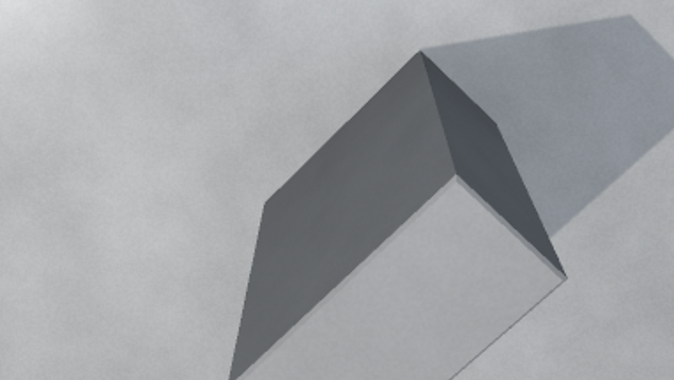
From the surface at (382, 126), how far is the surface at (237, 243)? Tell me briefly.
That's roughly 6.9 cm.
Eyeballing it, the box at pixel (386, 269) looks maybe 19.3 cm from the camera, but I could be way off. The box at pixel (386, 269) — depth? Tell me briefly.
The depth is 19.2 cm.
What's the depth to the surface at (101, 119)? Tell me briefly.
Roughly 28.5 cm from the viewpoint.
